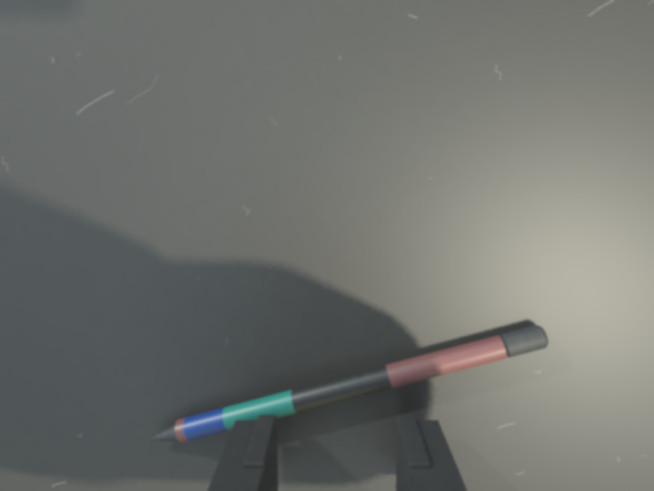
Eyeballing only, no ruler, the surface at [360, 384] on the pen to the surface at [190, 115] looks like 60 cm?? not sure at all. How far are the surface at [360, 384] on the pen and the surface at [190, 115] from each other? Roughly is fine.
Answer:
approx. 10 cm
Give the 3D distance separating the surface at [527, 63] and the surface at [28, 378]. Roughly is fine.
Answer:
approx. 19 cm
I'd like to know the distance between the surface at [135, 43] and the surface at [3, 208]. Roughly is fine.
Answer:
approx. 7 cm
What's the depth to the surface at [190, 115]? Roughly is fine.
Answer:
approx. 15 cm
